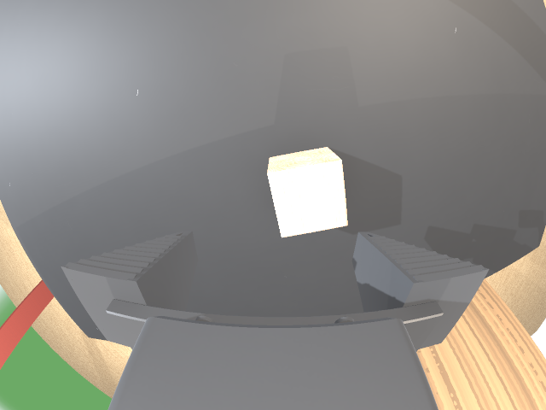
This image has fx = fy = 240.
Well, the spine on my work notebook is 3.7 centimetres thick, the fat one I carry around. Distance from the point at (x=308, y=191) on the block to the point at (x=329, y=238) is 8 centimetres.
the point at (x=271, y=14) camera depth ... 13 centimetres
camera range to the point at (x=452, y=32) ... 12 centimetres
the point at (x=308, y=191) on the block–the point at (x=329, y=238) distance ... 8 centimetres
